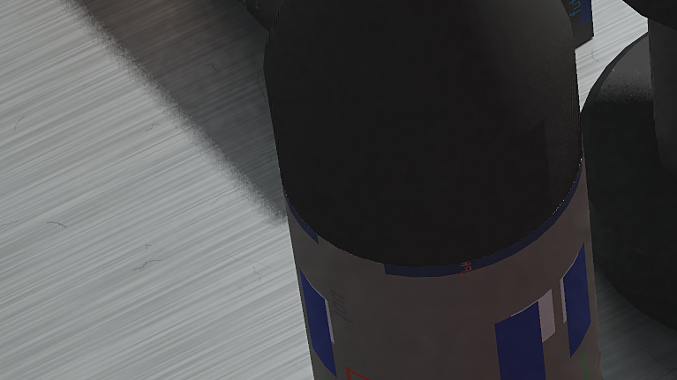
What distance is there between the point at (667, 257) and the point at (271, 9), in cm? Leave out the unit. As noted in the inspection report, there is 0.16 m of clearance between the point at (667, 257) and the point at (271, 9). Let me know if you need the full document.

16

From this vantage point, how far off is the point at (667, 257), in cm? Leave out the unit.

116.6

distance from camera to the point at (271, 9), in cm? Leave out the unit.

126.2

